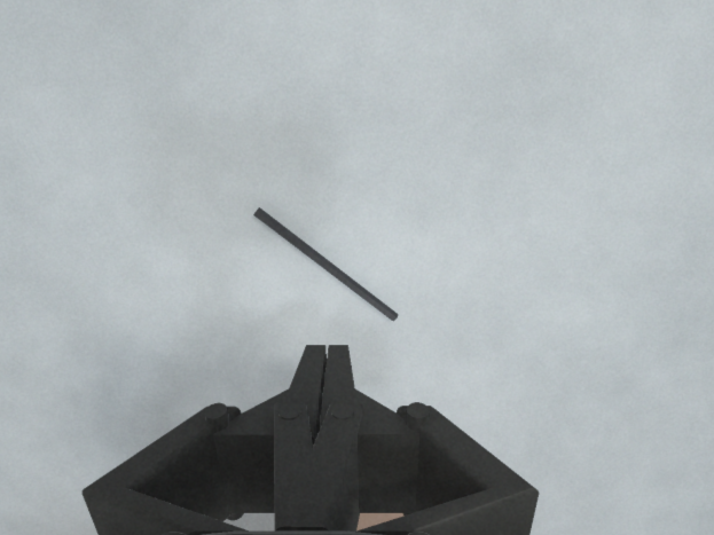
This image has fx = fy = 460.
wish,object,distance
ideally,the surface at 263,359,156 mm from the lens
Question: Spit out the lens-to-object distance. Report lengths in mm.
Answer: 185

